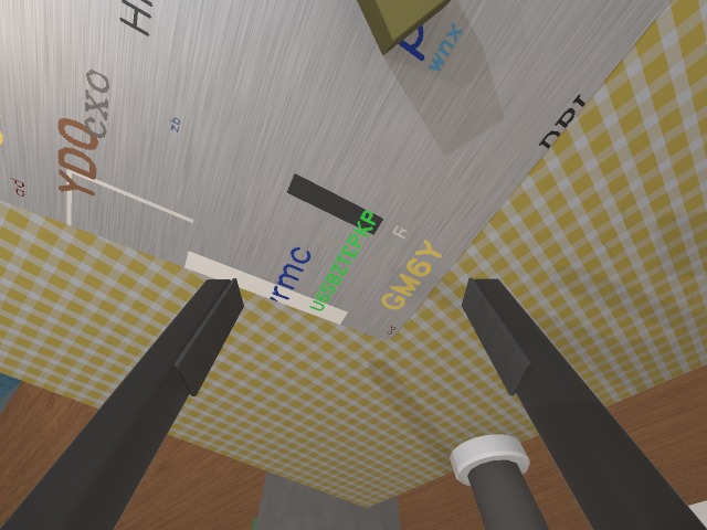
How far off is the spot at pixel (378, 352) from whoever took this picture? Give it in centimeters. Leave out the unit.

23.7

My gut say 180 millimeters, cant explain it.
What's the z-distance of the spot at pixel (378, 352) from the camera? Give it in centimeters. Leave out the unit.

23.7

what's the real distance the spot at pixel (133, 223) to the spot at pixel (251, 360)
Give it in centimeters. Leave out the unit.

14

